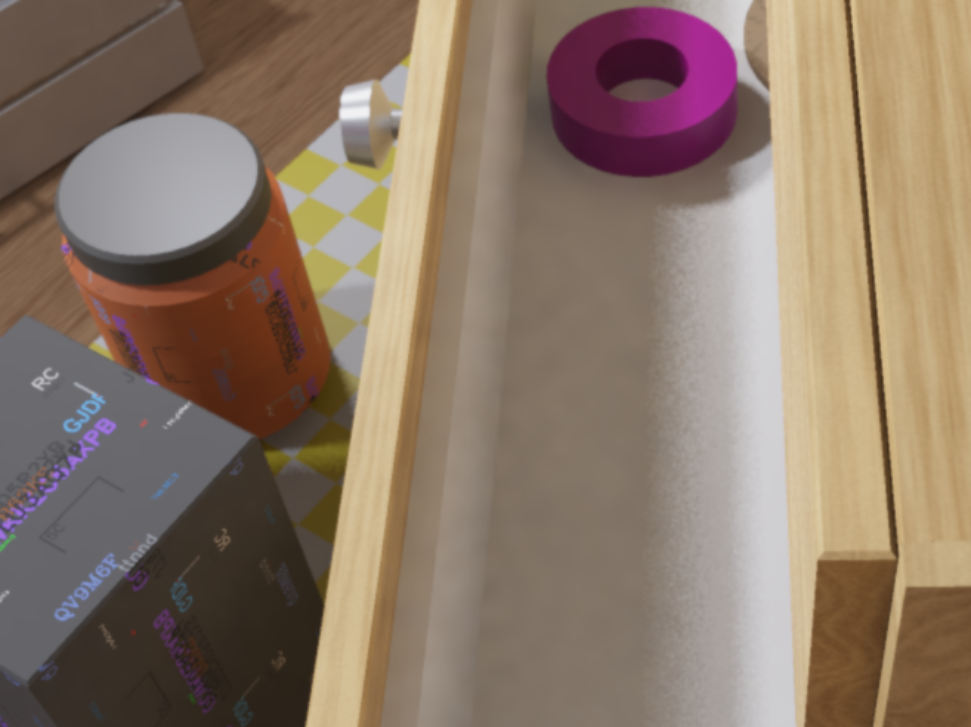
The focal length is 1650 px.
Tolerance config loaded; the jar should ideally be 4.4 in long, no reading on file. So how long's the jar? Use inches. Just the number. 4.9
